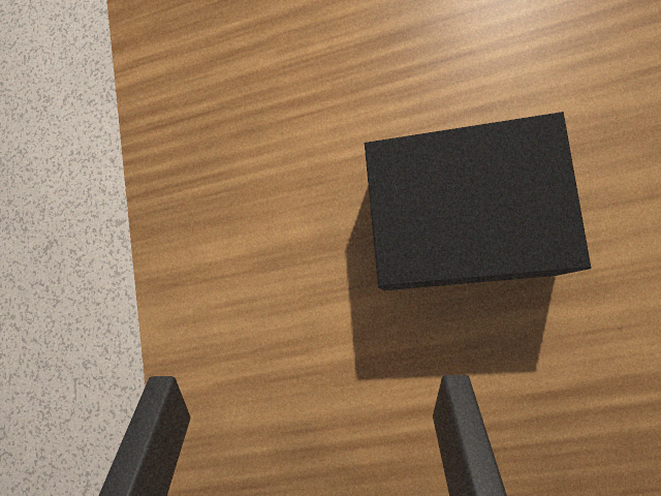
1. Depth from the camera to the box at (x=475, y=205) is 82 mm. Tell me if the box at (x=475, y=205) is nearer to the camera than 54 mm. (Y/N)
N
